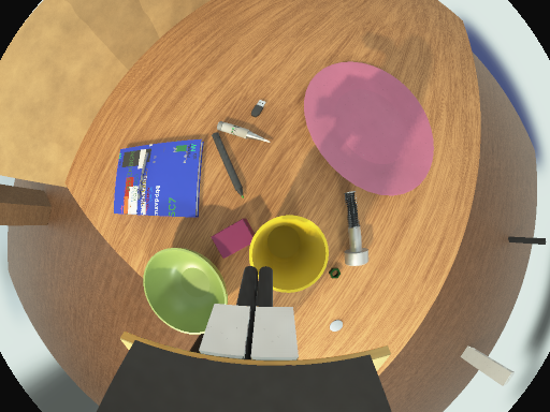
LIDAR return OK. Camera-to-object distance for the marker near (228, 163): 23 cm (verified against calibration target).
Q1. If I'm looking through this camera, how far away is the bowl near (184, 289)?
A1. 23 cm

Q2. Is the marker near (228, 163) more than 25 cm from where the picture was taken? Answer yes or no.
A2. no

